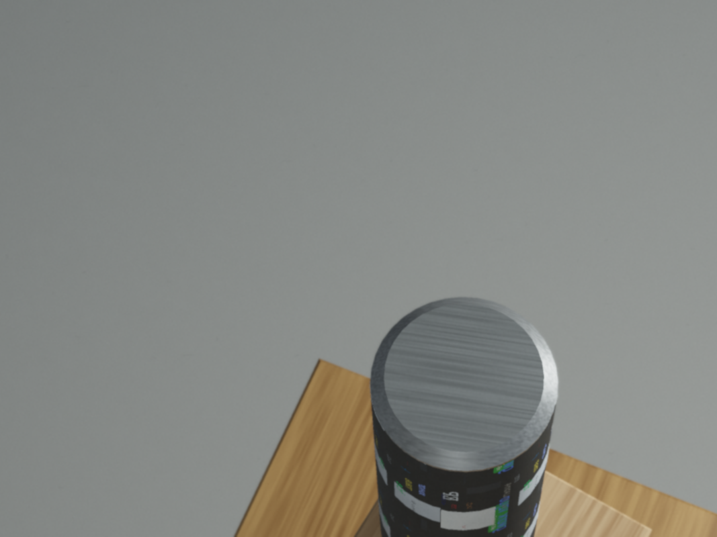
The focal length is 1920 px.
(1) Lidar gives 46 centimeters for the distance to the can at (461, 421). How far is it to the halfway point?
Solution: It works out to 23 centimeters.
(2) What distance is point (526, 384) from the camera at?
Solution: Depth: 46.4 centimeters.
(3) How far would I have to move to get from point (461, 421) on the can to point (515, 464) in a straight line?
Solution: Straight line: 1.8 centimeters.
